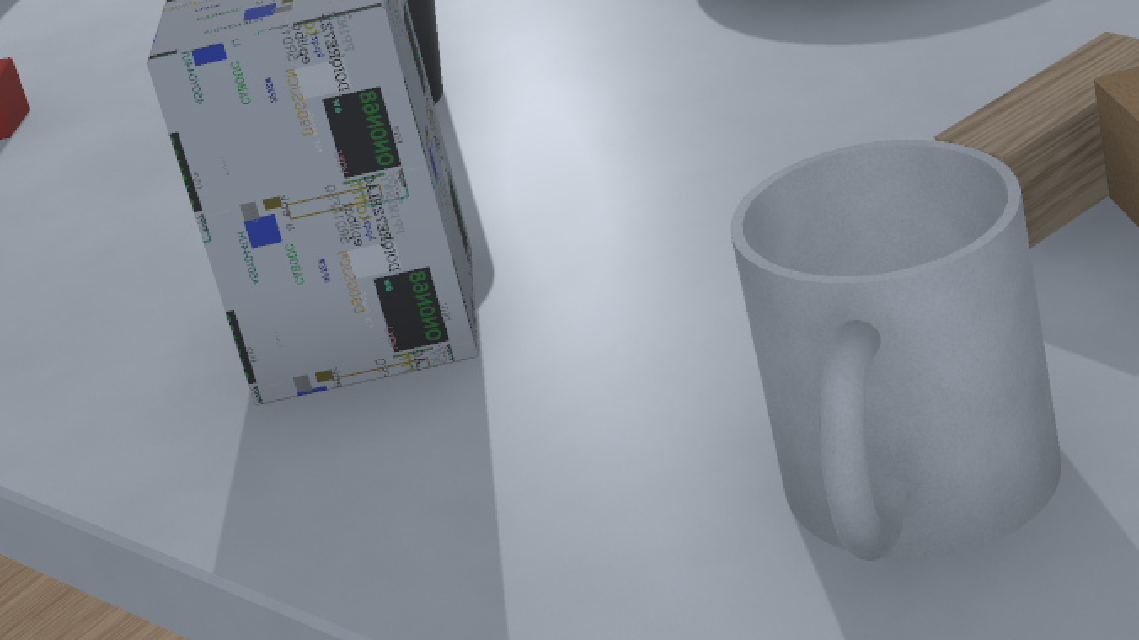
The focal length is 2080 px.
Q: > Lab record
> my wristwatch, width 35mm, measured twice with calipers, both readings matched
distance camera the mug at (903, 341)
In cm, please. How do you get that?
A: Real size ≈ 6.7 cm
Endpoints: (760, 371), (1040, 329)
Size in pixels = √((1040 − 760)² + (371 − 329)²) = 283 px
Depth = focal length × real size / size in pixels = 2080 × 6.7 / 283 = 49.2 cm
